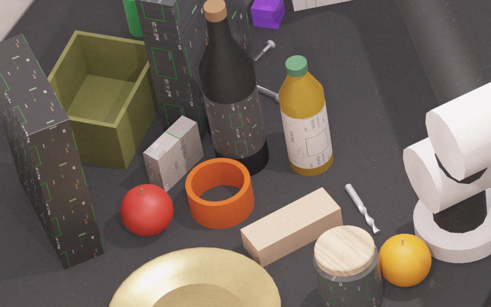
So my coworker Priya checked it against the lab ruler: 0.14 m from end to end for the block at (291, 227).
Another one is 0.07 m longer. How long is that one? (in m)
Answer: 0.21 m
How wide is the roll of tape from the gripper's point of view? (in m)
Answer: approx. 0.09 m
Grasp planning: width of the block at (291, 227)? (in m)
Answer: approx. 0.06 m
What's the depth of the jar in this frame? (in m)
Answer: approx. 2.92 m
